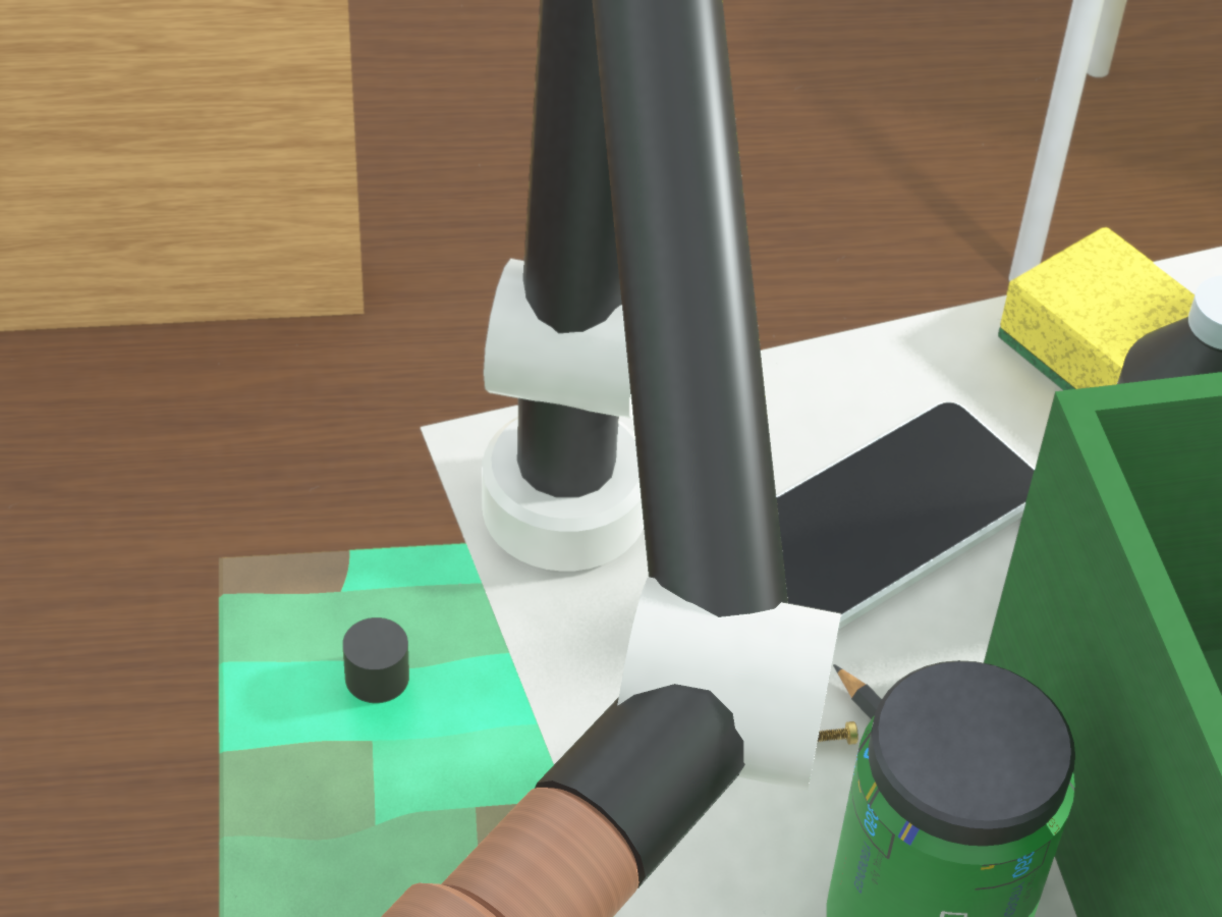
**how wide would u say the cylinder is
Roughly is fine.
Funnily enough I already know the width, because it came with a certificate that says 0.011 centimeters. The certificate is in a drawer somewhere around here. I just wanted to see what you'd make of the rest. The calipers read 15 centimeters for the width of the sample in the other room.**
That 0.011 centimeters doesn't fit this picture. I'd estimate 3 centimeters.

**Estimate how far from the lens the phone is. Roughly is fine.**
around 106 centimeters

